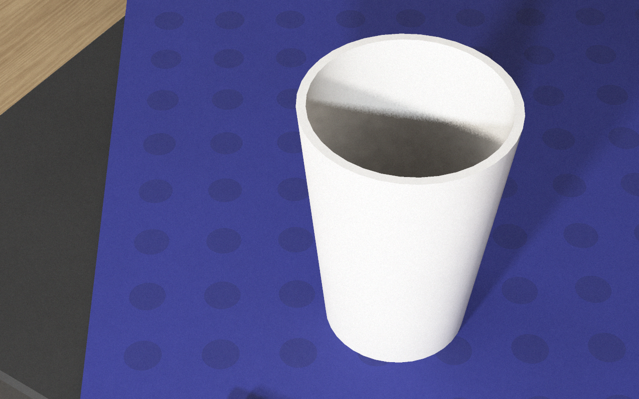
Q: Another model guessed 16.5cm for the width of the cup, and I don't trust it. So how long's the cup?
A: 10.9cm
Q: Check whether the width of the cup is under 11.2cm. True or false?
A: true
